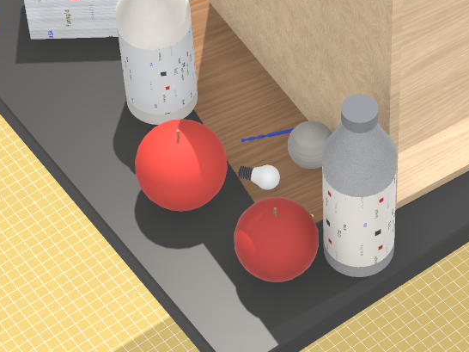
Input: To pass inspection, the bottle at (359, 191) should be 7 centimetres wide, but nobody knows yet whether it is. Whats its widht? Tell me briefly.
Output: For the bottle at (359, 191), the width is 6 centimetres.
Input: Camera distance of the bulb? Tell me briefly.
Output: The bulb sits 173 centimetres from the camera.
